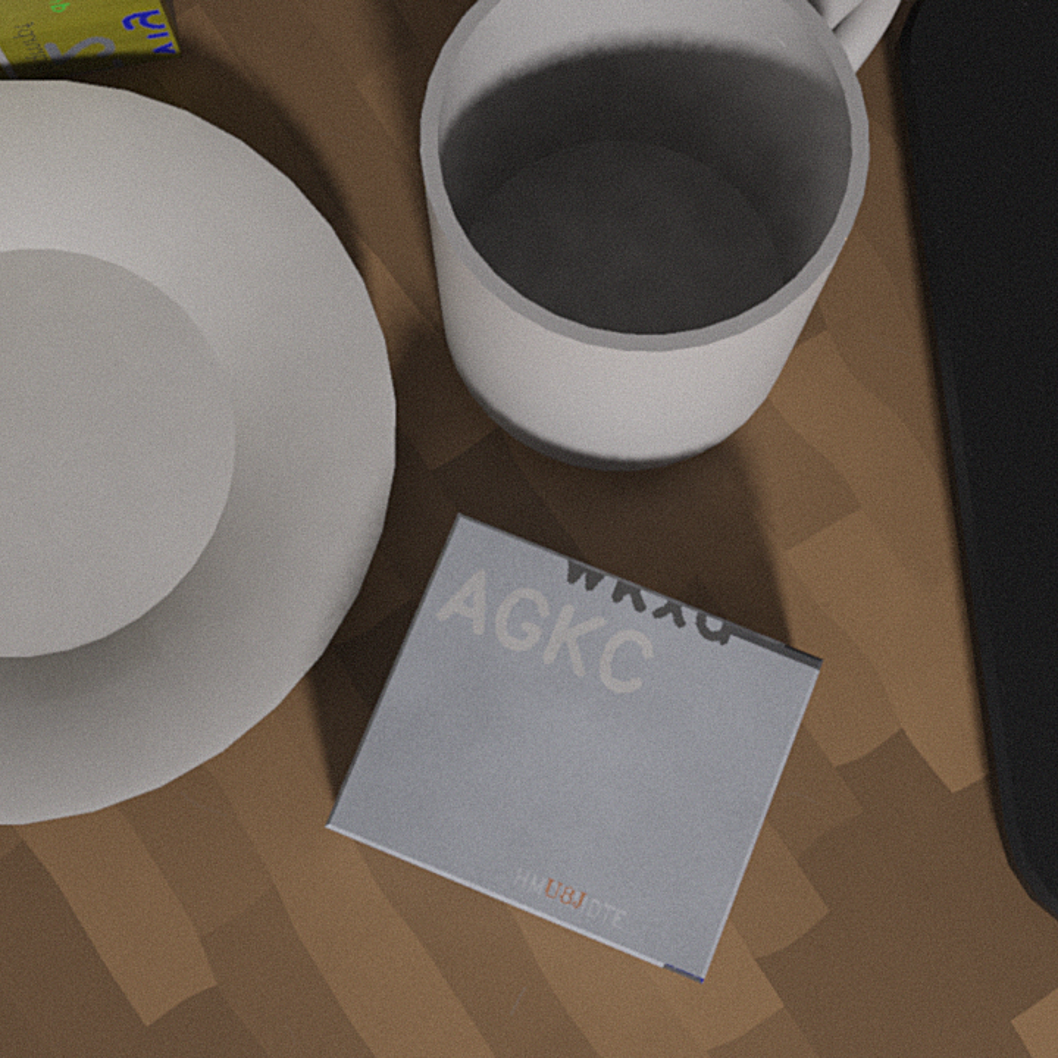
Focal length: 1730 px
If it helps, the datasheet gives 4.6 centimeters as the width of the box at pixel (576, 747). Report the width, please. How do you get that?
True size = 4.6 cm (as stated)
There's nothing to calculate: the width is 4.6 cm.
